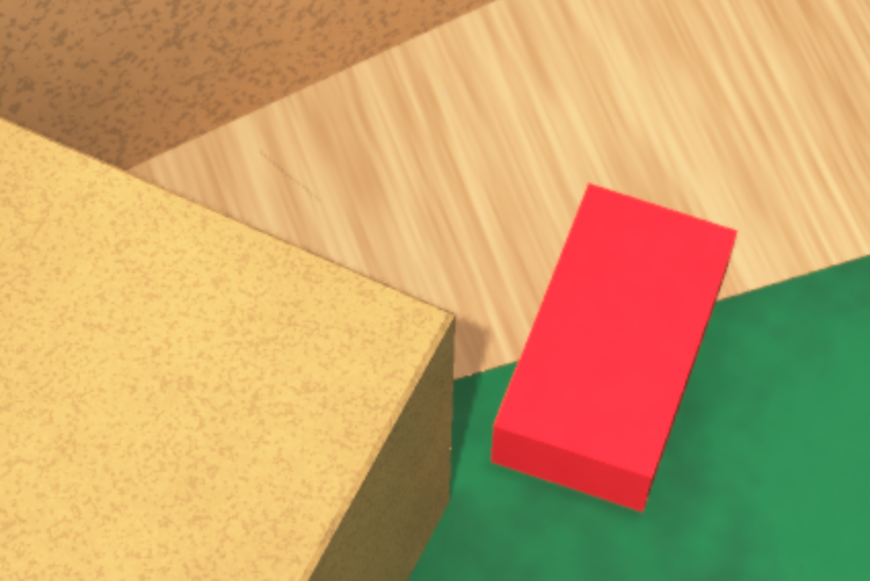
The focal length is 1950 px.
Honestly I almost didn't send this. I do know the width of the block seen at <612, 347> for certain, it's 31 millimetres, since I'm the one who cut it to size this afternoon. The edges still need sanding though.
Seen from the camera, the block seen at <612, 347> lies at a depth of 368 millimetres.
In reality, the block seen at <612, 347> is 31 millimetres wide.
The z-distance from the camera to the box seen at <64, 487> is 287 millimetres.
